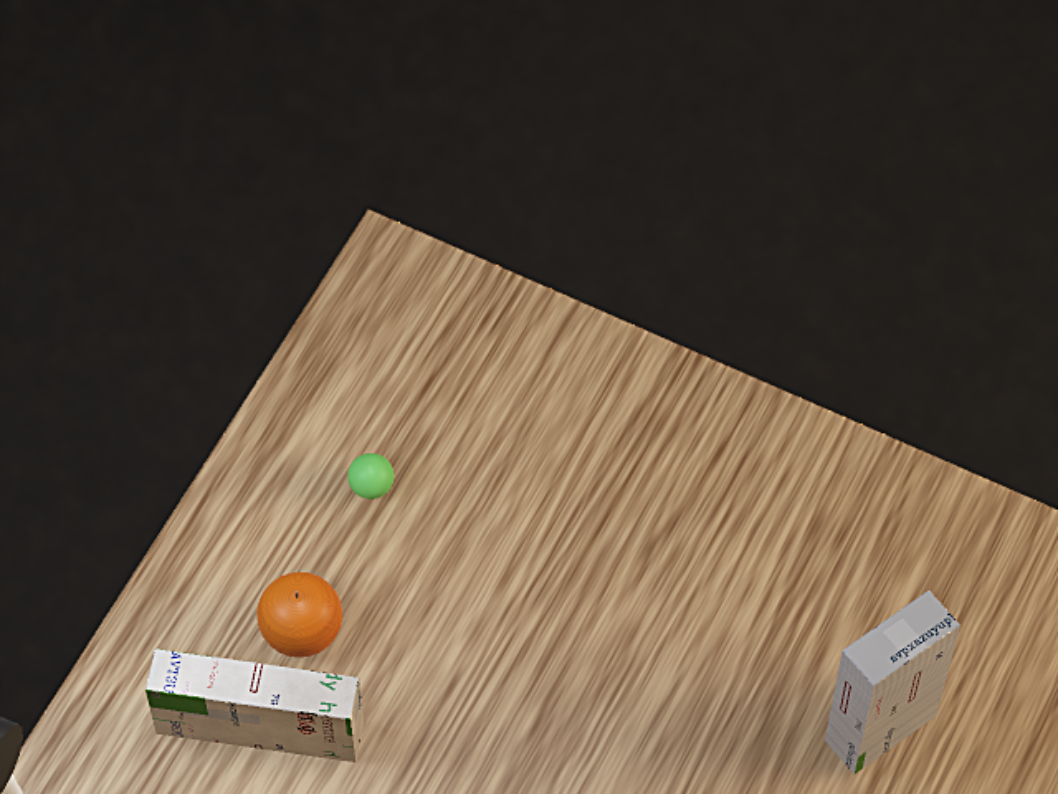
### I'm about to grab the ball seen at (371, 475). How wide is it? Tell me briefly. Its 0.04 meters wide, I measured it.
0.04 meters wide.

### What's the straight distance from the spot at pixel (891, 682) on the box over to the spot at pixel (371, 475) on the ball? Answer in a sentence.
I get 0.52 meters.

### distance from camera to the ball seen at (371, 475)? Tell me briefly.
2.86 meters from the camera.

